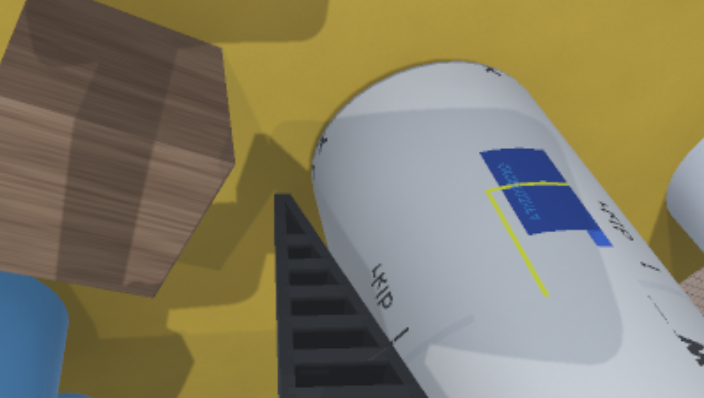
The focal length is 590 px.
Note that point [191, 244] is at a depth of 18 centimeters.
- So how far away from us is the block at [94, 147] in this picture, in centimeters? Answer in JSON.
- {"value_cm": 9.5}
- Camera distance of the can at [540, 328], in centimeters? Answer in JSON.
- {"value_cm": 9.8}
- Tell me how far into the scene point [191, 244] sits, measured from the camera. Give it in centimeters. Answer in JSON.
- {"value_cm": 18}
